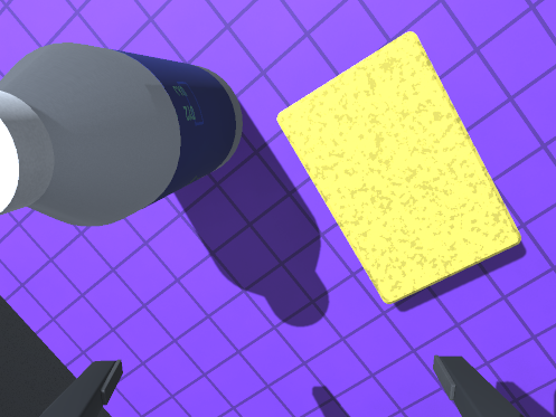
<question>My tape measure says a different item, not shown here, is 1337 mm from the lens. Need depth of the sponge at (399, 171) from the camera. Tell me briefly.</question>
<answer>225 mm from the camera.</answer>
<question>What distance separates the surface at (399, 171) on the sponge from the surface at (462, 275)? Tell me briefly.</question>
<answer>Somewhere around 75 mm.</answer>
